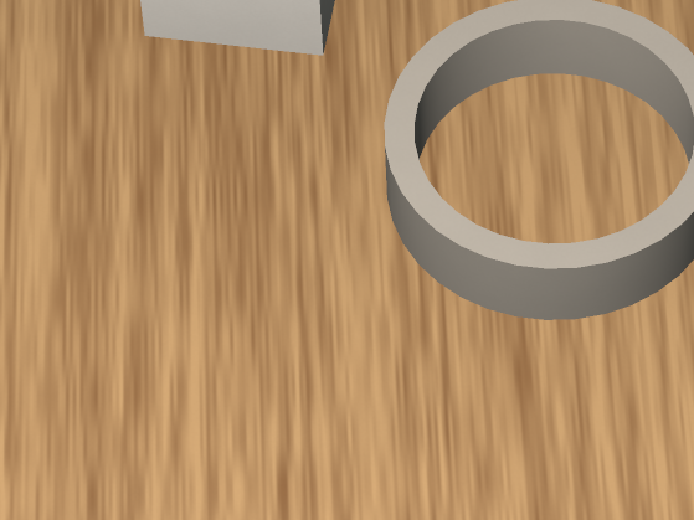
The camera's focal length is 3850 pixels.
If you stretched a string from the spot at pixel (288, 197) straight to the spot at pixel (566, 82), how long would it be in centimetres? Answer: 8.7 centimeters
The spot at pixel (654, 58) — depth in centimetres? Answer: 105.6 centimeters
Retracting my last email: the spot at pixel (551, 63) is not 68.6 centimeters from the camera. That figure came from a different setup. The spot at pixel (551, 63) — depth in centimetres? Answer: 107.8 centimeters
